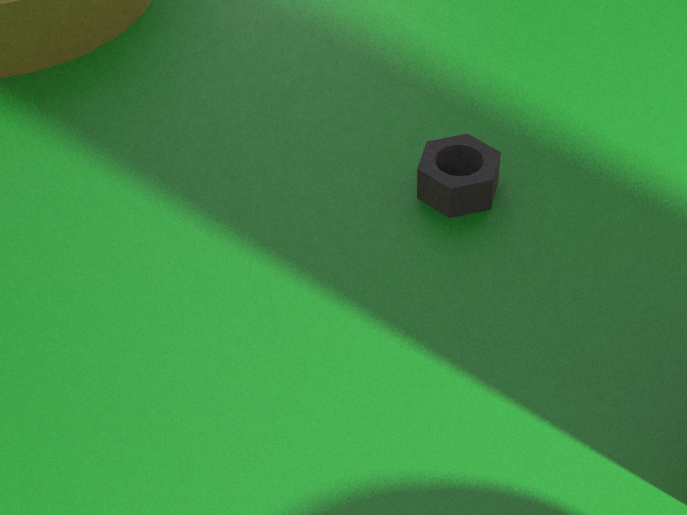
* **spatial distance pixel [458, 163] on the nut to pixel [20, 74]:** 13.7 cm.
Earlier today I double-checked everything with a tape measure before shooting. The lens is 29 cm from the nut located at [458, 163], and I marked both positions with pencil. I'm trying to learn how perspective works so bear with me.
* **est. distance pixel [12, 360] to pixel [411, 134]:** 12.5 cm.
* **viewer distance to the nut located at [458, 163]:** 29 cm.
